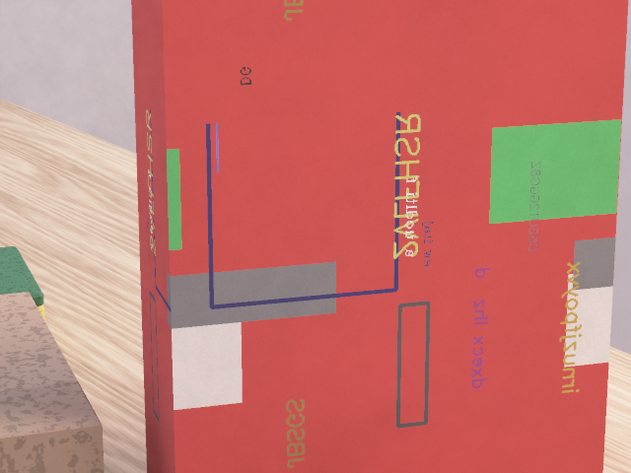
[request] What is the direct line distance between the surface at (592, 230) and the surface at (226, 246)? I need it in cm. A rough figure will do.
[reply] 14 centimetres
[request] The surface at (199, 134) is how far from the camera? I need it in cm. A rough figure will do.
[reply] 55 centimetres
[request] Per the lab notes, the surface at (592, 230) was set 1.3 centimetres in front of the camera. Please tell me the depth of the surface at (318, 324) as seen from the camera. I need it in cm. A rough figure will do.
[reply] 58 centimetres
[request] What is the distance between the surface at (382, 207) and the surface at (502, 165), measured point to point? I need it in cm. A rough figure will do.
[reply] 5 centimetres
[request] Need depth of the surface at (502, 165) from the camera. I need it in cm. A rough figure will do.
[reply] 59 centimetres
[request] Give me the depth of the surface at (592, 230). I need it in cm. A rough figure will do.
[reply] That 1.3 centimetres doesn't fit this picture. I'd estimate 61 centimetres.
